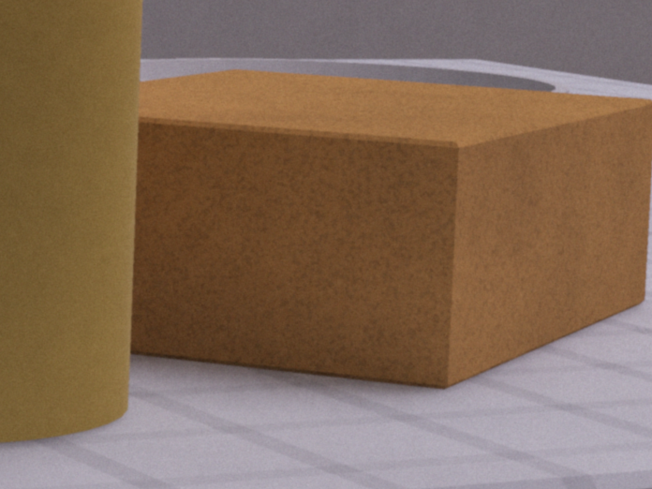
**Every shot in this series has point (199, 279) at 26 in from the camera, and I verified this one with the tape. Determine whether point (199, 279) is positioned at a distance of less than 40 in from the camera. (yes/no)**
Yes.

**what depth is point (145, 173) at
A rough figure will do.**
26 in.

